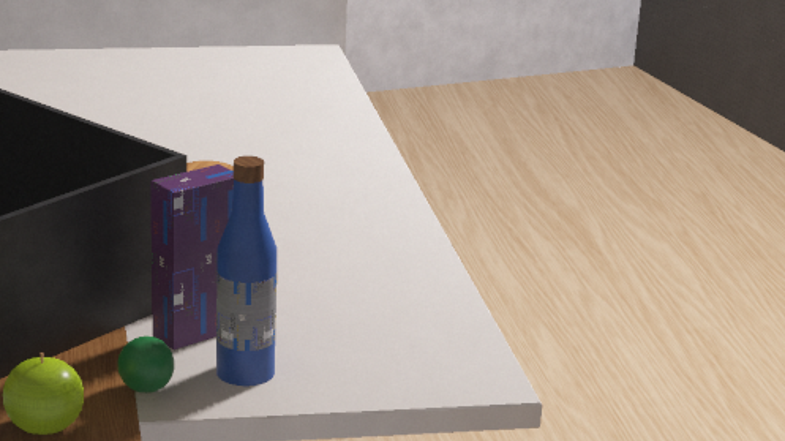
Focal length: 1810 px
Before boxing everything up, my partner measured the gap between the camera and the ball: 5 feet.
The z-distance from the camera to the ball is 5 feet.
